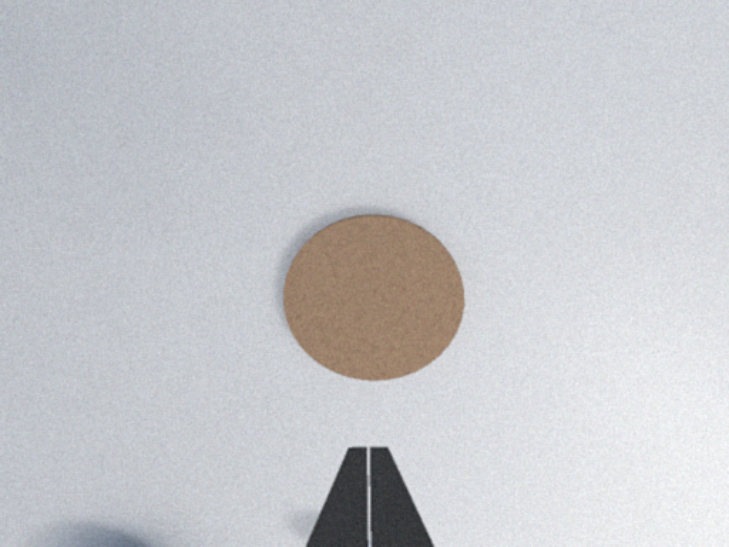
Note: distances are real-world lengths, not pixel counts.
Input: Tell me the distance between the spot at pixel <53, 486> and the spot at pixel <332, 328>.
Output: About 22.8 cm.
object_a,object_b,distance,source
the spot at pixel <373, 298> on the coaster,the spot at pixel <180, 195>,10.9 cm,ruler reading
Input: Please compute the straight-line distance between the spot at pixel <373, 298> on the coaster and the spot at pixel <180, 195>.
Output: 10.9 cm.
